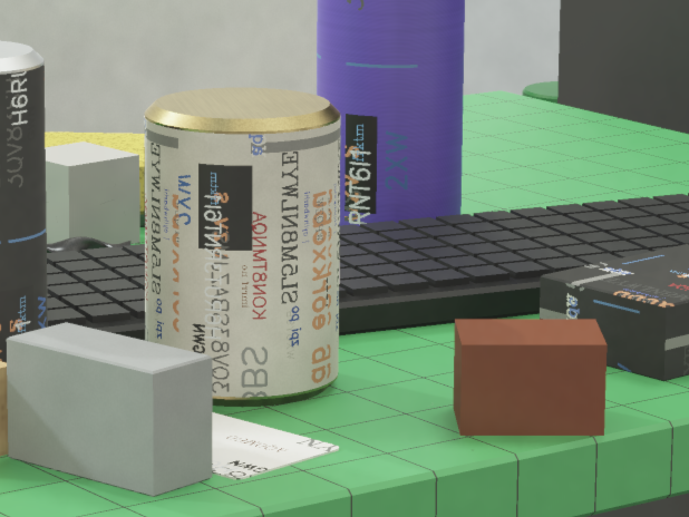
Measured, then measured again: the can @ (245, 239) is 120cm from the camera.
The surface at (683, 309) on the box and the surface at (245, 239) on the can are 17.9cm apart.
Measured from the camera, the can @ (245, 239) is 120cm away.
